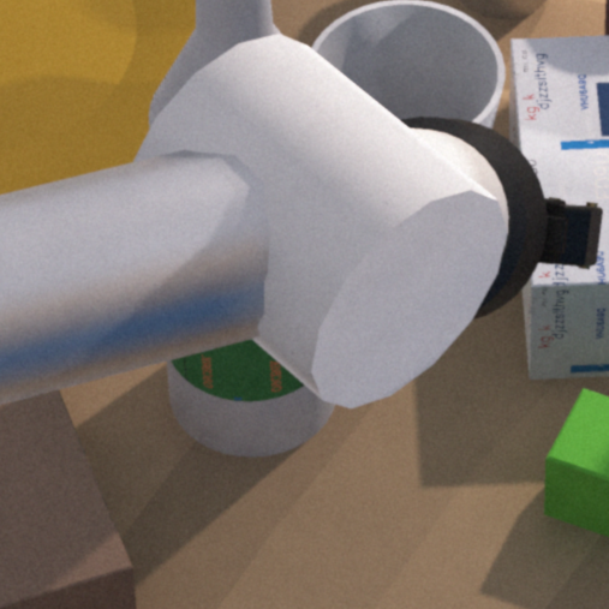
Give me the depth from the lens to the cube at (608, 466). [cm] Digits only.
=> 200
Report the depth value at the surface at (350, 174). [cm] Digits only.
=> 155
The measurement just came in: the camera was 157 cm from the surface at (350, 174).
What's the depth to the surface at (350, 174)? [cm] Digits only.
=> 157
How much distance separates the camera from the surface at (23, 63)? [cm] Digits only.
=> 224
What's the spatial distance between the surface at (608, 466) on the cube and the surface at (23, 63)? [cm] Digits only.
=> 39
